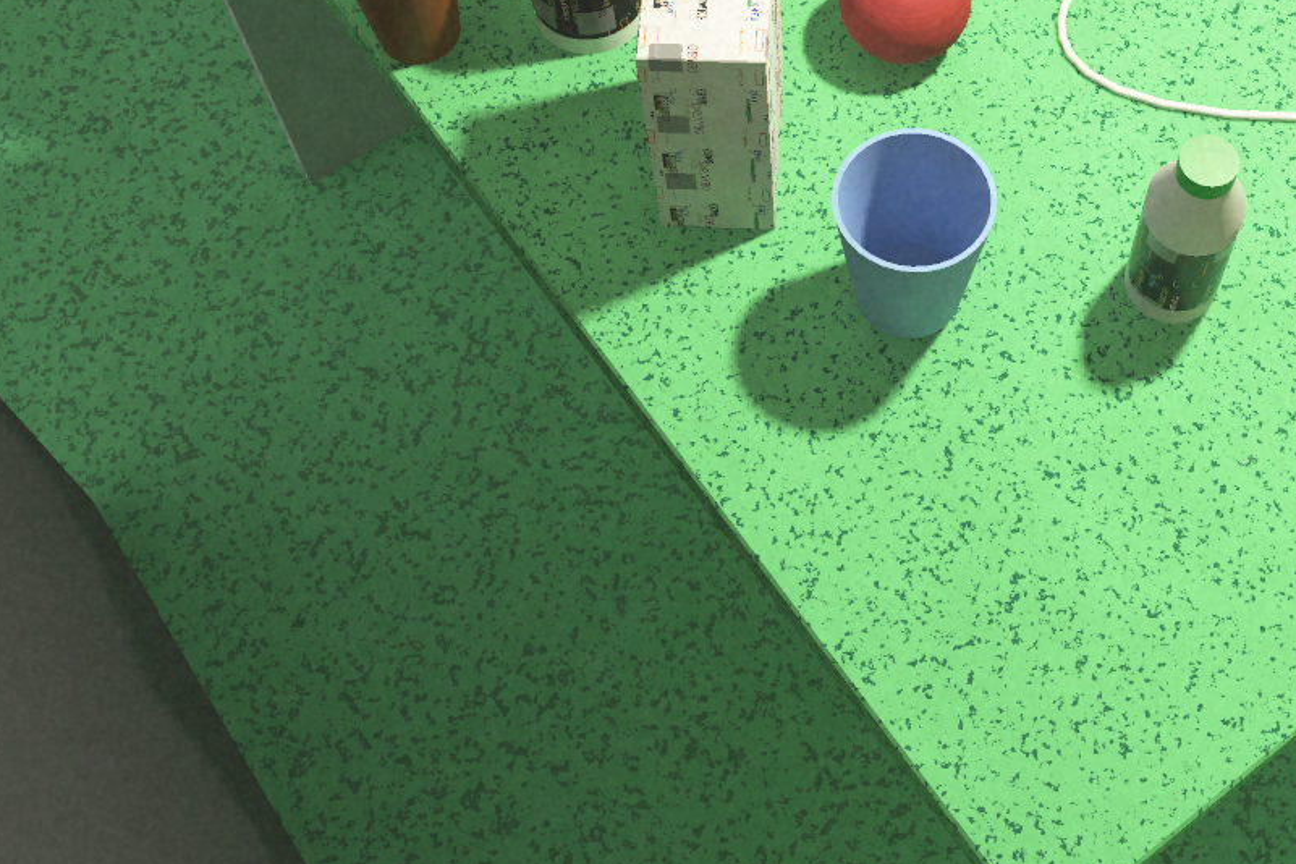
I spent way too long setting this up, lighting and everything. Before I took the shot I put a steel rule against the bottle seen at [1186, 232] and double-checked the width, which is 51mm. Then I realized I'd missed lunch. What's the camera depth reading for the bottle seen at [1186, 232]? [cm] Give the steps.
Physical span = 5.1 cm, as given
Opposite edges: (1141, 213), (1233, 243)
Span in pixels = √((1233 − 1141)² + (243 − 213)²) = 97 px
Focal length ≈ 1960 px
Distance from the camera = focal length × physical span ÷ span in pixels = 1960 × 5.1 ÷ 97 = 103.1 cm
